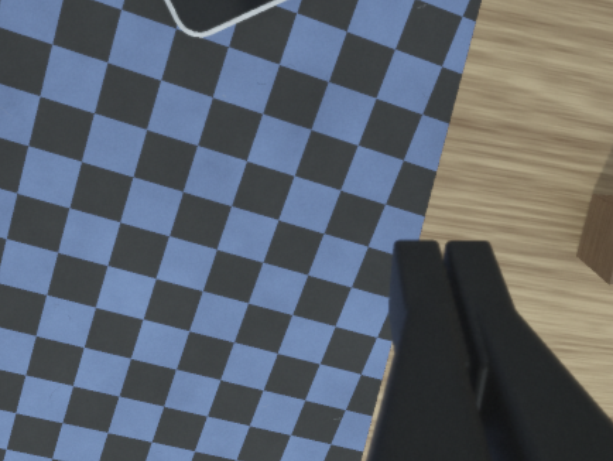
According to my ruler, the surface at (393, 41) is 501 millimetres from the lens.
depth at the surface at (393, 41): 501 millimetres
